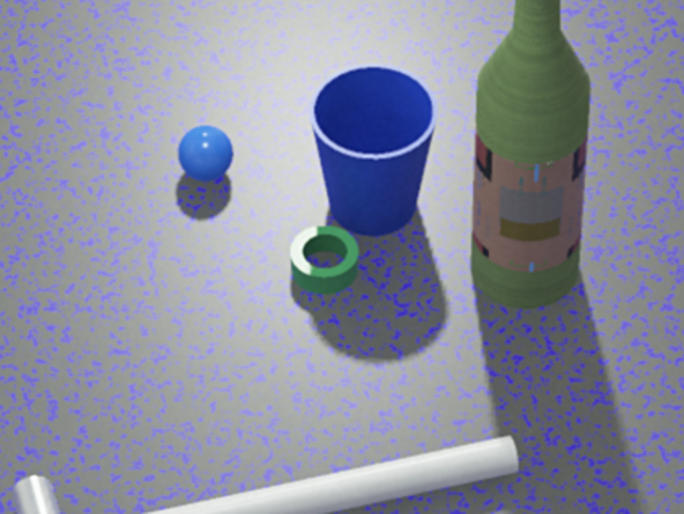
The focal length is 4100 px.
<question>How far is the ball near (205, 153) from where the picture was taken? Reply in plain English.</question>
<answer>Roughly 289cm from the viewpoint.</answer>
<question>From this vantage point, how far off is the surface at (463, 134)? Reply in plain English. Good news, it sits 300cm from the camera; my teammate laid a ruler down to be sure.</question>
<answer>300cm from the camera.</answer>
